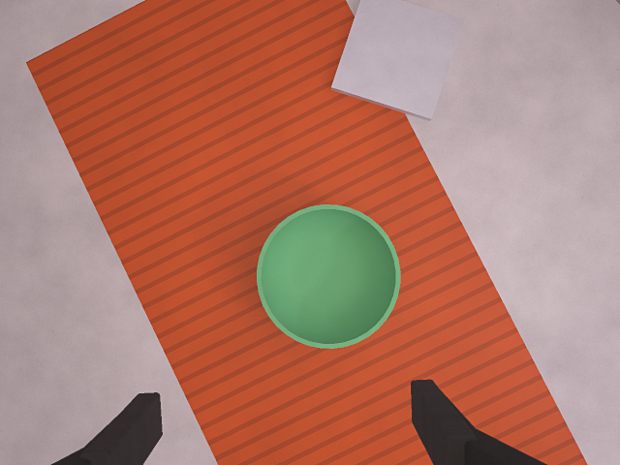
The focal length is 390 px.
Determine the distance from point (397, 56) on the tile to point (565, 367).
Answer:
around 254 millimetres
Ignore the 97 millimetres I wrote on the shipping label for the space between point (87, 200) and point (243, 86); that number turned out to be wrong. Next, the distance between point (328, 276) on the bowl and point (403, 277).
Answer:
around 55 millimetres
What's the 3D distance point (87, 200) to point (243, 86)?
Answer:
around 146 millimetres
